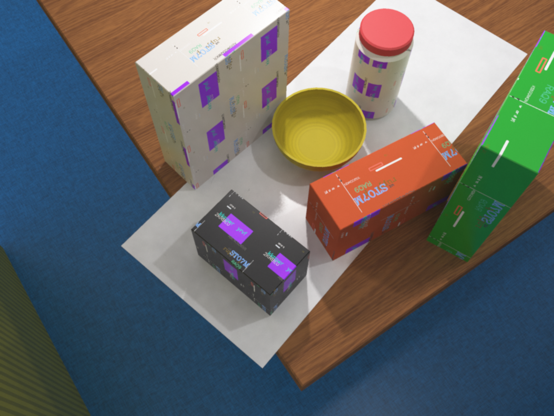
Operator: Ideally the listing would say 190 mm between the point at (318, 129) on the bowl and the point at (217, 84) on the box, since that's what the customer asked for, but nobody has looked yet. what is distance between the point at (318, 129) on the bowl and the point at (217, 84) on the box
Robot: Approximately 212 mm
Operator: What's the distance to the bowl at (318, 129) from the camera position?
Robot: Approximately 831 mm
